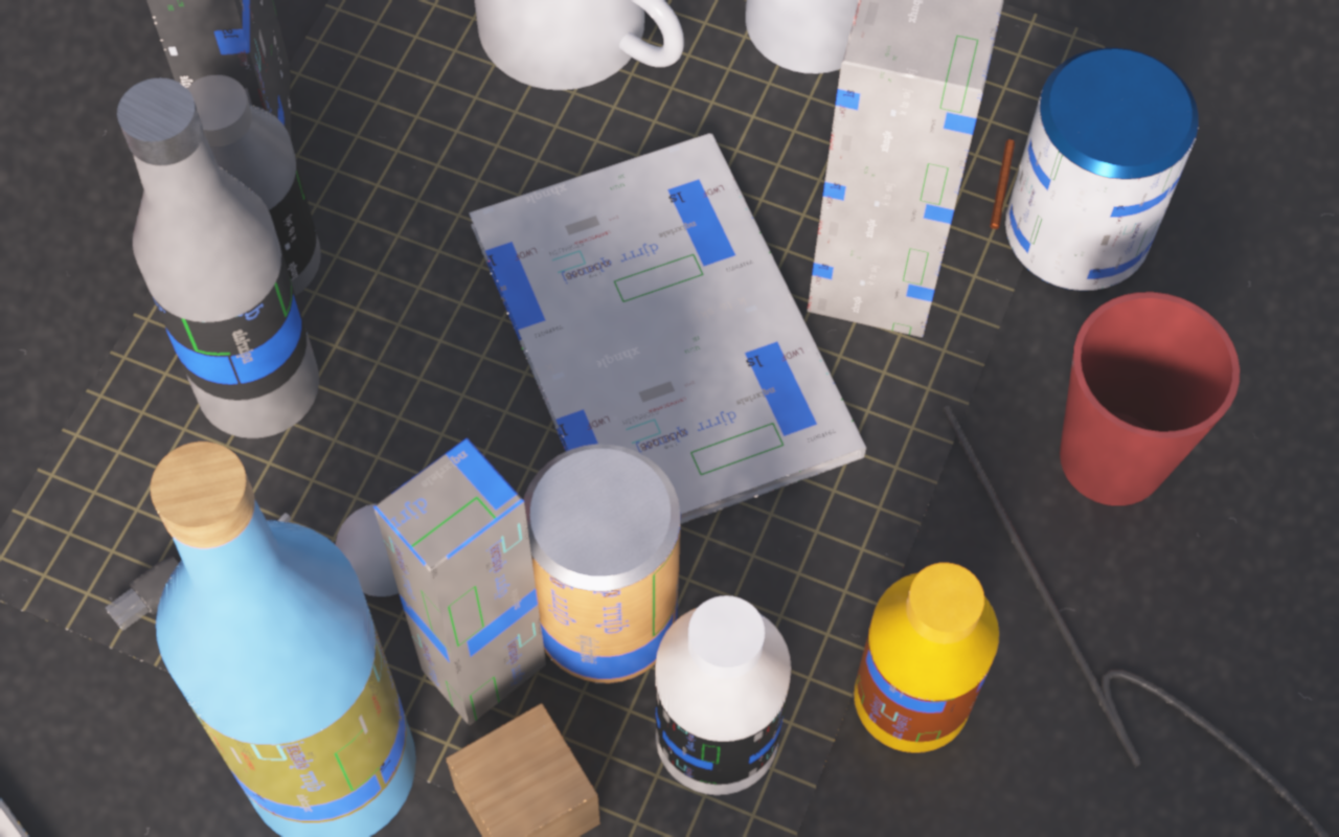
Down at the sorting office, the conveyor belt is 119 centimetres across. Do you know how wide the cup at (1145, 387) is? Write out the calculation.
Depth ≈ 91.1 cm
Edge pixels: (1076, 341), (1193, 447)
Size in pixels = √((1193 - 1076)² + (447 - 341)²) = 158 px
Focal length ≈ 2040 px
Physical size = depth × size in pixels / focal length = 91.1 × 158 / 2040 = 7.1 cm
